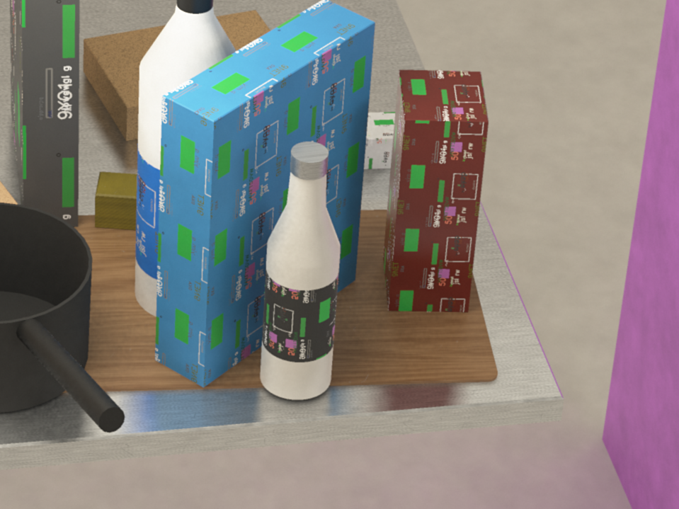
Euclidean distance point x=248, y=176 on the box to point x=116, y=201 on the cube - 0.27 meters.
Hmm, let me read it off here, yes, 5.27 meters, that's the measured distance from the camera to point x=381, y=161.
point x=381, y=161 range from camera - 5.27 meters.
